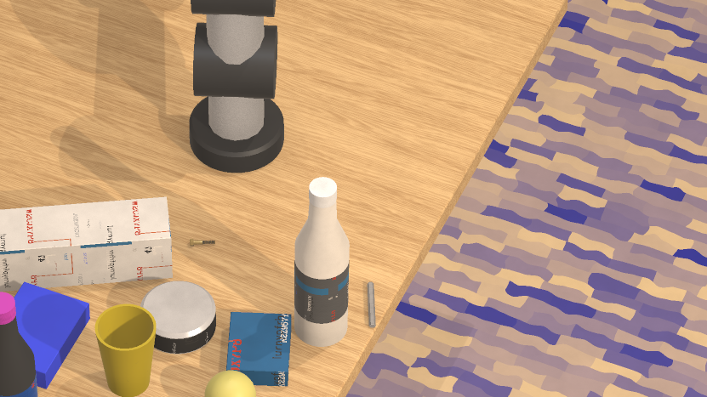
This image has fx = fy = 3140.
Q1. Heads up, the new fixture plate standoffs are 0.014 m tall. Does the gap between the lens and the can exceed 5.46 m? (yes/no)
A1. no

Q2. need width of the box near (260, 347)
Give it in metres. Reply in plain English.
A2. 0.07 m wide.

